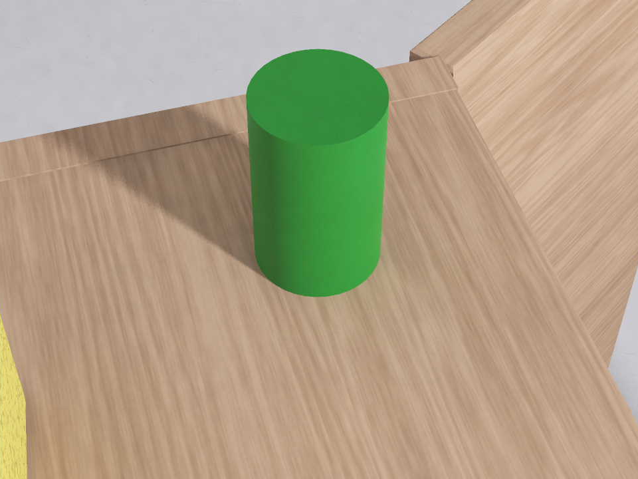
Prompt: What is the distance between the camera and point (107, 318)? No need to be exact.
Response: 0.27m

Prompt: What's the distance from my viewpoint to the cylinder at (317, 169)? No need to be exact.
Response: 0.25m

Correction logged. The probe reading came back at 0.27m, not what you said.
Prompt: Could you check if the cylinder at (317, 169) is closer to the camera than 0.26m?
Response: no

